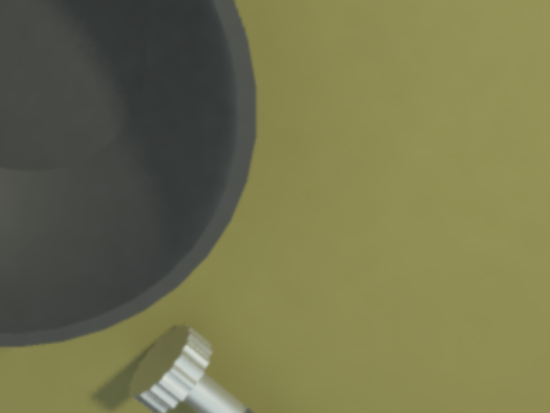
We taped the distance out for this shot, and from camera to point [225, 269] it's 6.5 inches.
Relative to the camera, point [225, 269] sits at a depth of 6.5 inches.
